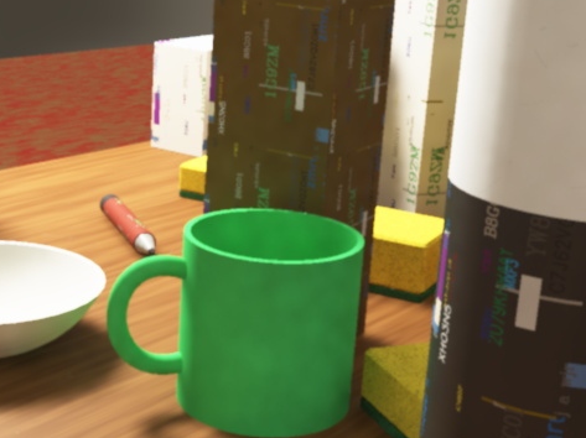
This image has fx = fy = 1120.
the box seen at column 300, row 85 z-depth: 22.5 inches
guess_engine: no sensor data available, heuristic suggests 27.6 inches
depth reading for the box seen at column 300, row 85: 22.5 inches
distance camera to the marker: 30.9 inches
